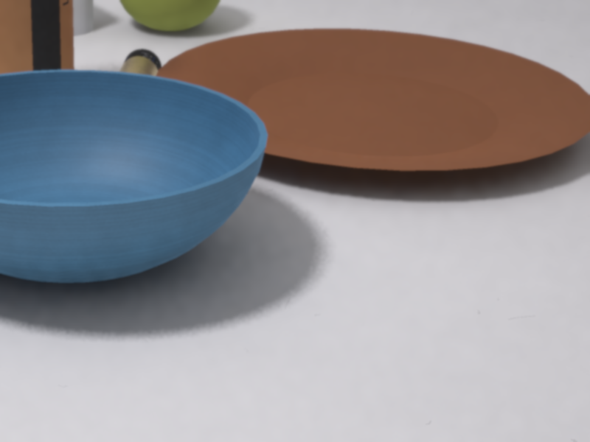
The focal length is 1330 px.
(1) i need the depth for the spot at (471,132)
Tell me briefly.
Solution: Estimated at 0.684 metres.
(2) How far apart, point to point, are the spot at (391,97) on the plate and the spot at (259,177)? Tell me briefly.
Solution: About 0.136 metres apart.
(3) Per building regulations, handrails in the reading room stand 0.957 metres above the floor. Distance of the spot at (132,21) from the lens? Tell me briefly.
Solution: 0.859 metres.
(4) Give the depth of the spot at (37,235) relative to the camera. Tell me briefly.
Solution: Approximately 0.463 metres.
